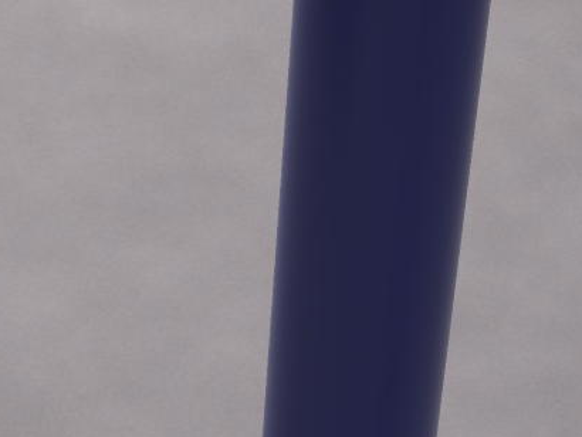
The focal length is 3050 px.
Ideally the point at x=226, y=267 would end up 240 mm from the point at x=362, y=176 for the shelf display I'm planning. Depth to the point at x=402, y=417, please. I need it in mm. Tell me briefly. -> Maybe 430 mm.
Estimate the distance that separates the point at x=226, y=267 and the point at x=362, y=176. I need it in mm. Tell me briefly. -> Looks like 205 mm.
